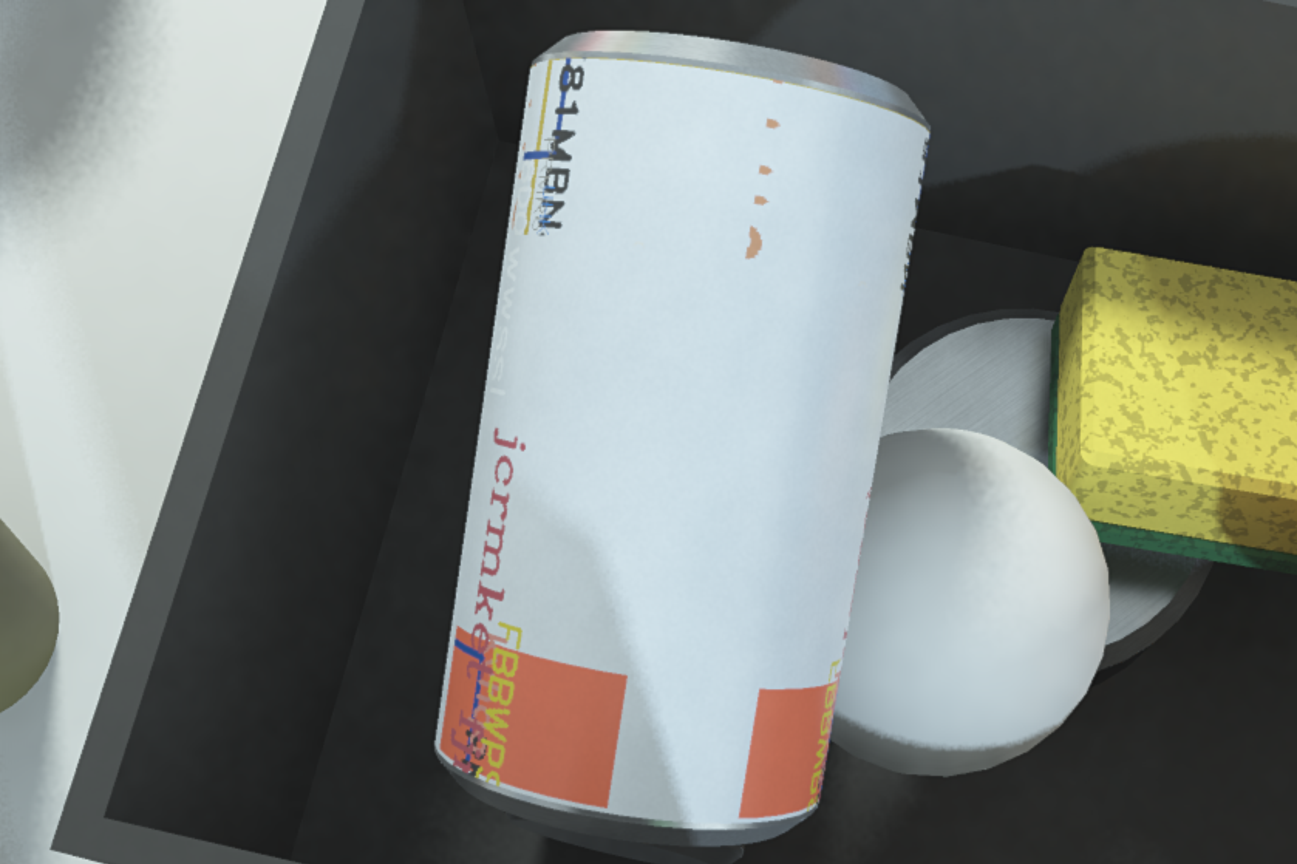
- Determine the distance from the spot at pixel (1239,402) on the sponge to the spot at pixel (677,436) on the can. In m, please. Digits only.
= 0.138
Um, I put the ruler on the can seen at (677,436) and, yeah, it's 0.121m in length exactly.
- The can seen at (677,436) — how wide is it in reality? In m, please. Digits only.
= 0.064
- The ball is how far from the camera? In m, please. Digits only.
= 0.304
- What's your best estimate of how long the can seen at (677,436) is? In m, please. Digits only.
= 0.121
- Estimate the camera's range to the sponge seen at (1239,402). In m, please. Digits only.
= 0.346
